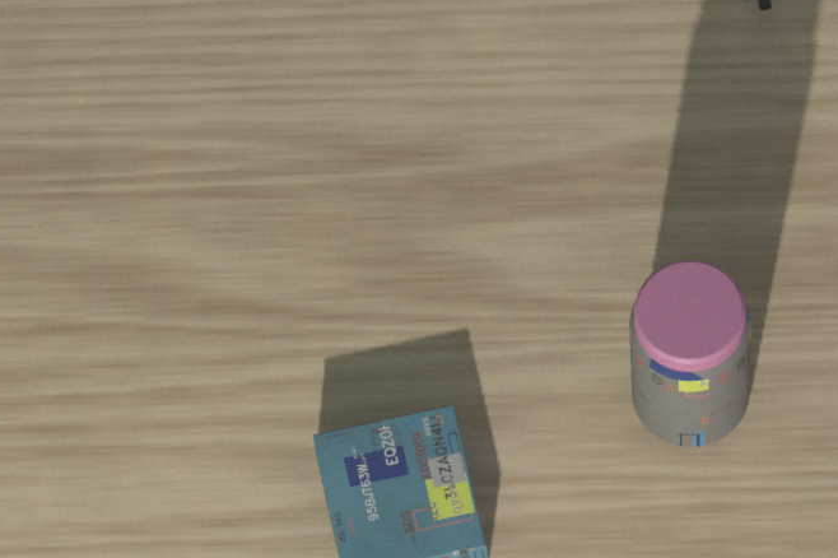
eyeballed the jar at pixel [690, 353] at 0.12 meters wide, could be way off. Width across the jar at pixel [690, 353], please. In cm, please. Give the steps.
Distance from the camera ≈ 331.5 cm
Opposite edges: (631, 353), (749, 353)
Span in pixels = 749 − 631 = 118 px
Focal length ≈ 6440 px
Real span = distance from the camera × span in pixels ÷ focal length = 331.5 × 118 ÷ 6440 = 6.1 cm
